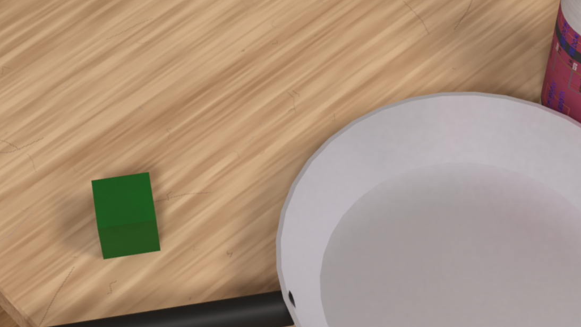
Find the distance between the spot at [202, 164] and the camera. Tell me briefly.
103.2 centimetres from the camera.
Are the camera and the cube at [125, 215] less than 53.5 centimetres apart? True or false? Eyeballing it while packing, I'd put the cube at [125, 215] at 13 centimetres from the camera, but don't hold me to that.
False
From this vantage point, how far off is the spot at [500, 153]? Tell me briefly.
Estimated at 102.1 centimetres.
